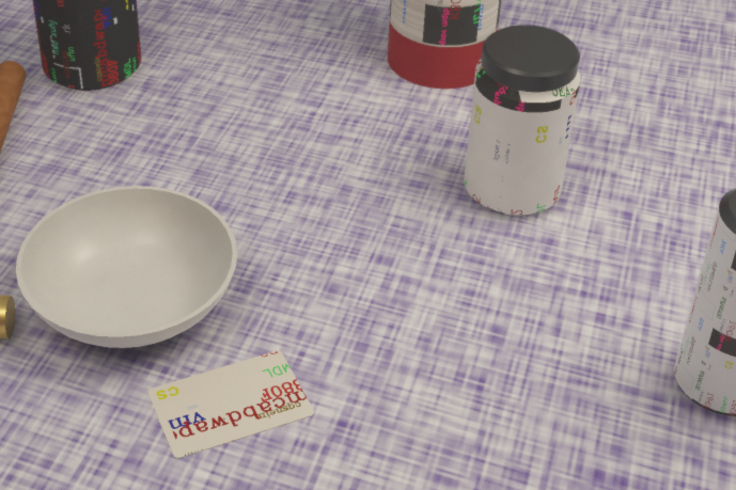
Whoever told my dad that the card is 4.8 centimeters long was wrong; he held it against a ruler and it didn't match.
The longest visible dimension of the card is 8.5 centimeters.
